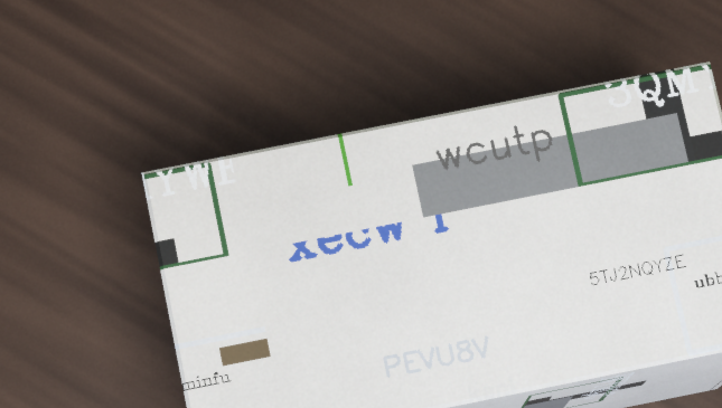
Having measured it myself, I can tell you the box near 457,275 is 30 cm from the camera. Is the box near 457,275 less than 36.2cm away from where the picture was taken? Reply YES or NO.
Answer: YES
